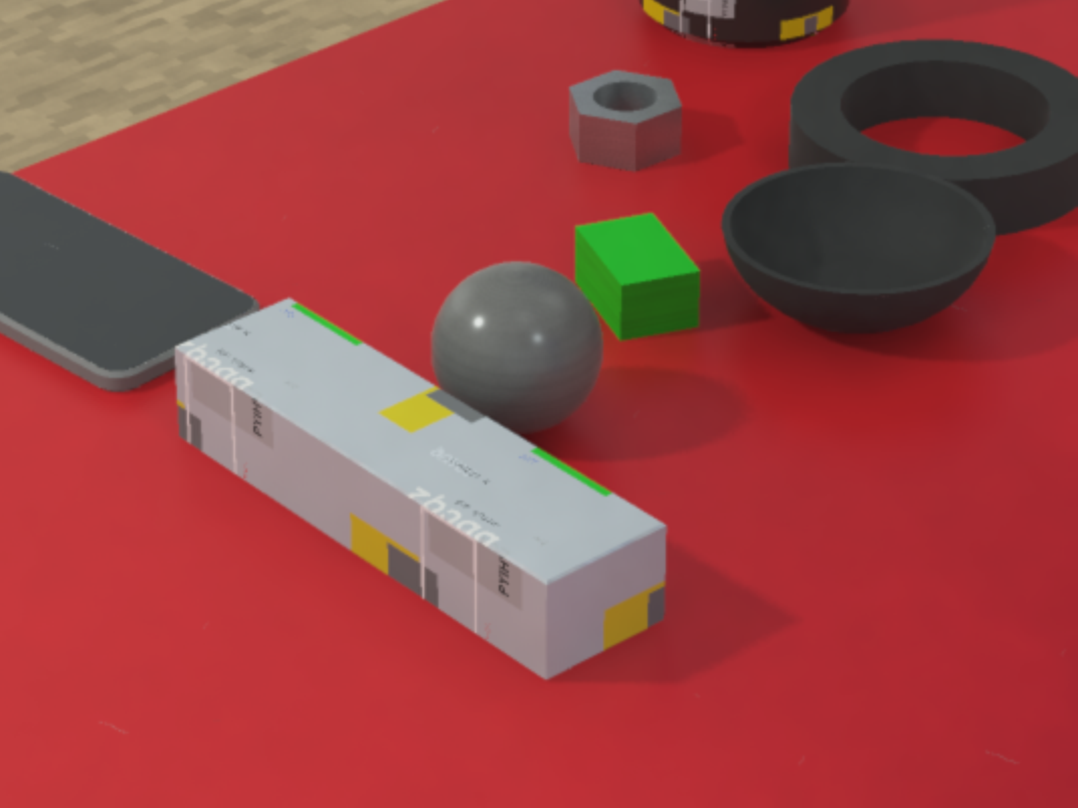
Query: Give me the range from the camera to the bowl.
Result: 1.36 meters
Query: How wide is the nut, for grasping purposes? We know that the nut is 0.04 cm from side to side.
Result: That 0.04 cm doesn't fit this picture. I'd estimate 0.04 meters.
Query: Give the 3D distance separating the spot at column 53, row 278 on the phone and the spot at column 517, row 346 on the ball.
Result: 0.2 meters
